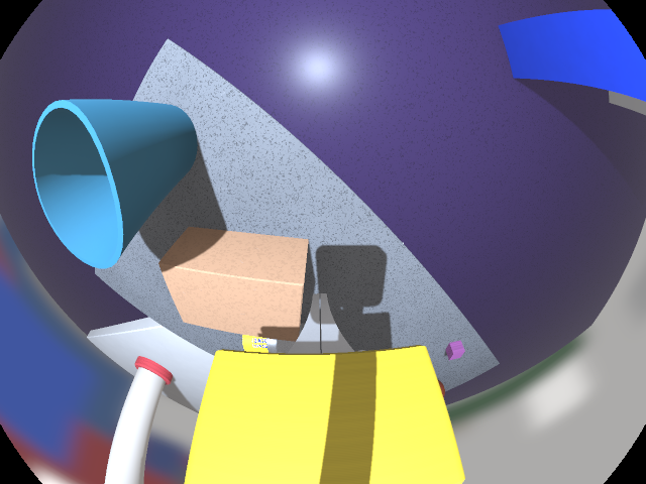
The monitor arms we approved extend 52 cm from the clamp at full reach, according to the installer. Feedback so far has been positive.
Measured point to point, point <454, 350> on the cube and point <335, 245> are 23 cm apart.
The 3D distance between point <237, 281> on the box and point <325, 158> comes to 83 cm.
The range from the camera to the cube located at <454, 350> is 24 cm.
